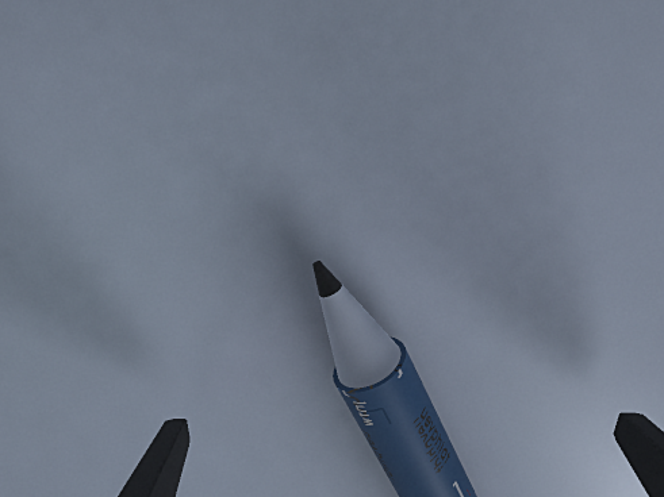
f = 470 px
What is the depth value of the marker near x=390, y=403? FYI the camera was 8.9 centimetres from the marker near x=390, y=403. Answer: 8.9 centimetres
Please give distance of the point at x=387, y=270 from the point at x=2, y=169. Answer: 7.5 centimetres
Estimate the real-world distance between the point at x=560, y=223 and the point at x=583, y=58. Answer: 3 centimetres
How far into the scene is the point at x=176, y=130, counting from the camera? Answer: 8.5 centimetres
